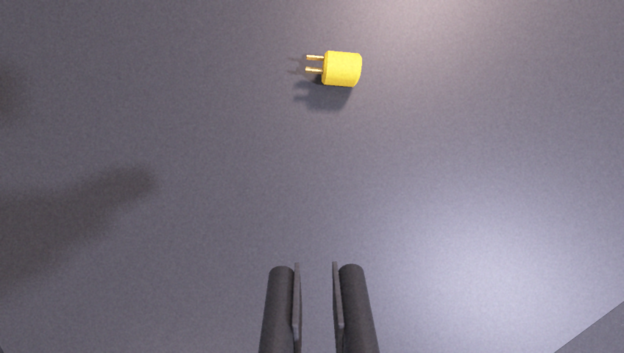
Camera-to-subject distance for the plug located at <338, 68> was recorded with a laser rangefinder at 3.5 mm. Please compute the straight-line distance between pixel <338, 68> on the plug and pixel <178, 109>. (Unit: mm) It comes to 154 mm.
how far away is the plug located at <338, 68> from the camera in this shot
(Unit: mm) It looks closer to 311 mm, so I'd double-check that 3.5 mm.
